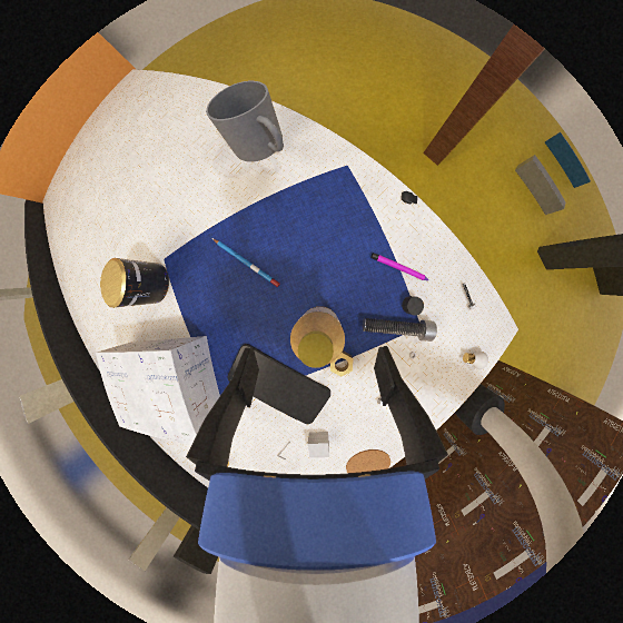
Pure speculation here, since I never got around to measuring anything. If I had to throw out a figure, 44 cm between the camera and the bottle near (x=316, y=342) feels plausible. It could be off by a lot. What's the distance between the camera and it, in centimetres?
18
